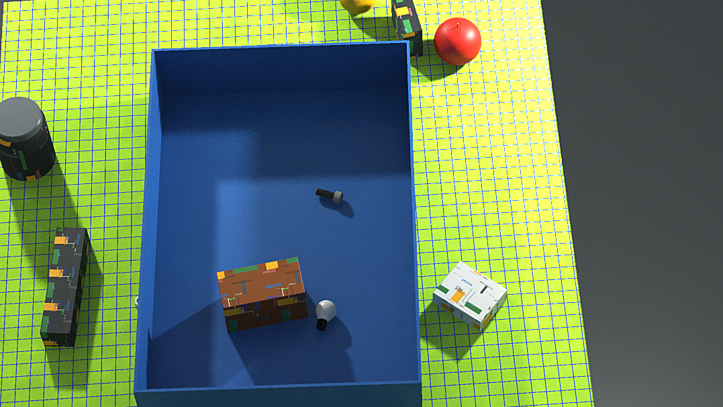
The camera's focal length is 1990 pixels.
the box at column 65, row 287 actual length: 0.19 m
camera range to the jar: 3.01 m
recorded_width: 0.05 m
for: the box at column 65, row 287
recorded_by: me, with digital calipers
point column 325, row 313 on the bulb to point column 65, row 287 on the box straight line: 0.37 m
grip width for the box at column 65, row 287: 0.05 m
